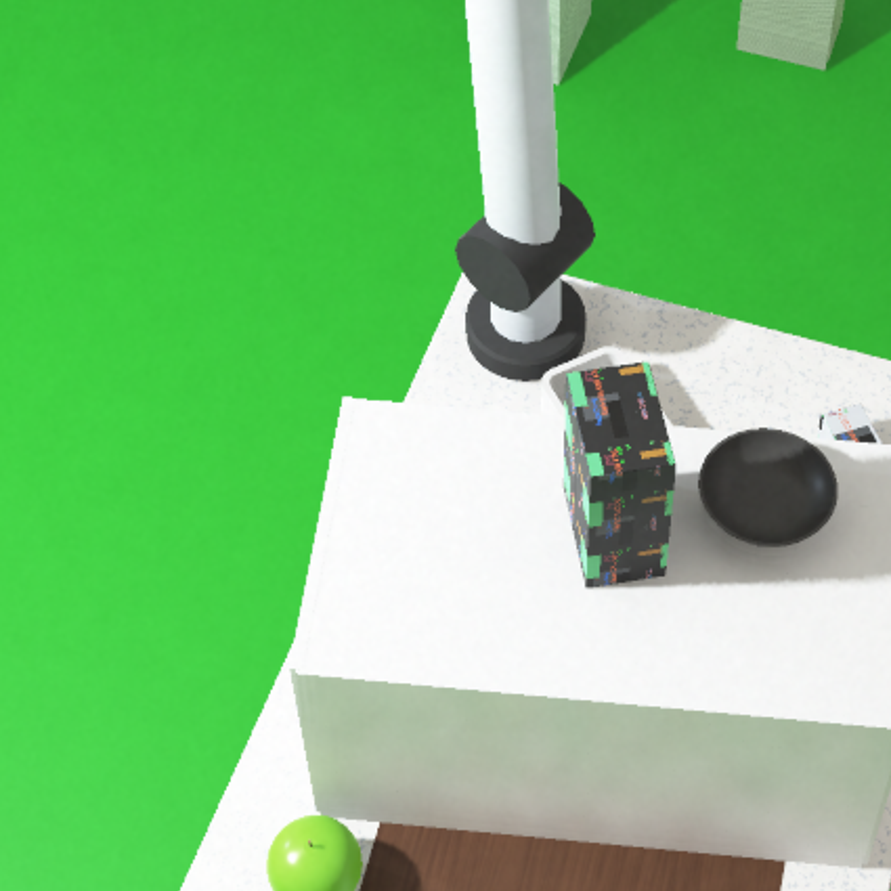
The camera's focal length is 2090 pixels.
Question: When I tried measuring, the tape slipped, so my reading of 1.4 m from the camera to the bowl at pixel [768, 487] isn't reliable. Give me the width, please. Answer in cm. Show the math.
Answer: Depth ≈ 171.5 cm
Edges: (699, 487), (837, 487)
Span in the image = 837 - 699 = 138 px
Real span = depth × span in the image / focal length = 171.5 × 138 / 2090 = 11.3 cm
